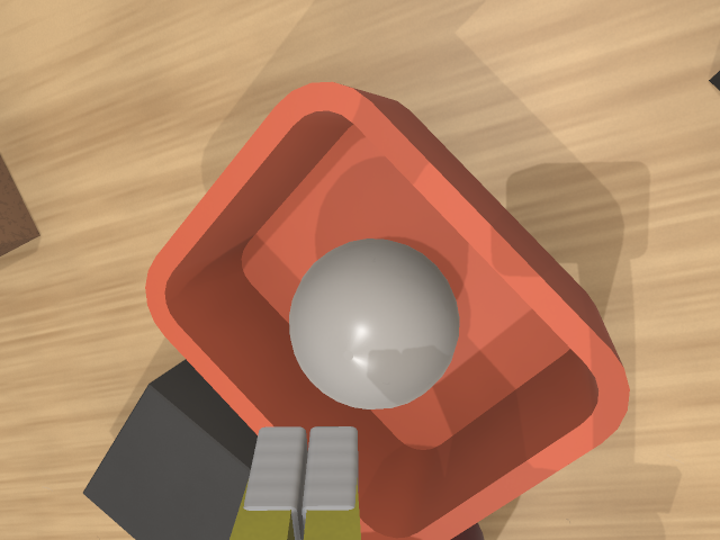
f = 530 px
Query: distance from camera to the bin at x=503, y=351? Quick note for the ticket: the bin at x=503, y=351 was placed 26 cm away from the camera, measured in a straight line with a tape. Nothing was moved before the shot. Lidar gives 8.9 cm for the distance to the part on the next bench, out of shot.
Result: 26 cm
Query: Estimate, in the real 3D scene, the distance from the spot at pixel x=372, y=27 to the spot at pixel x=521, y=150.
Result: 8.9 cm
